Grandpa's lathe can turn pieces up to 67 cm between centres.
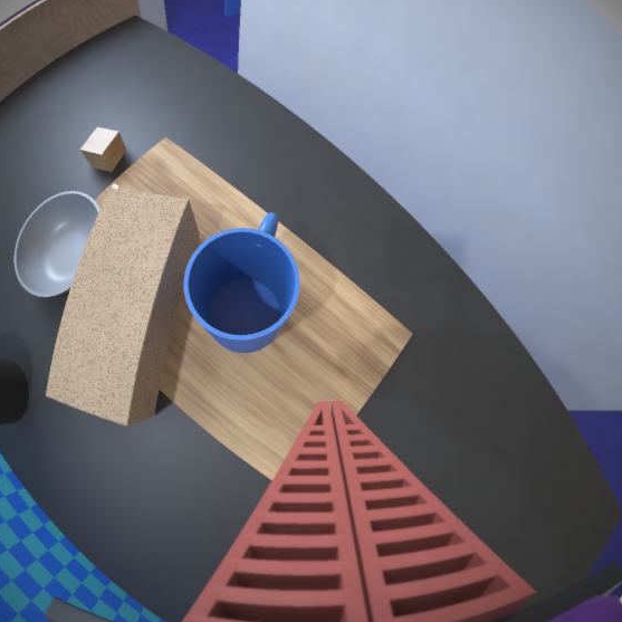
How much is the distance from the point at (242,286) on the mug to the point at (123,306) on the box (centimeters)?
12.1 cm
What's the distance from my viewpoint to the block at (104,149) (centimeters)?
28 cm
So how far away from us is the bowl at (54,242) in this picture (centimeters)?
27.8 cm
